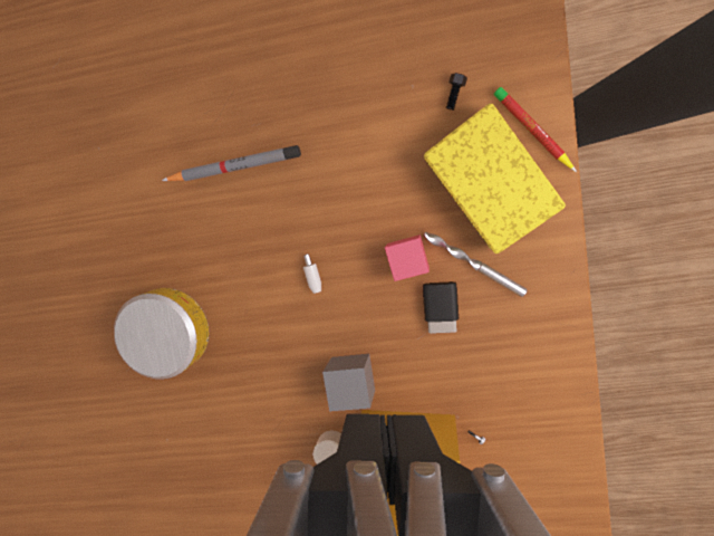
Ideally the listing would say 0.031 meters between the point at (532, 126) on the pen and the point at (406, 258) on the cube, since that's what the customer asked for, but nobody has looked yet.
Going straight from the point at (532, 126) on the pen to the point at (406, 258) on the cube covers 0.151 meters.
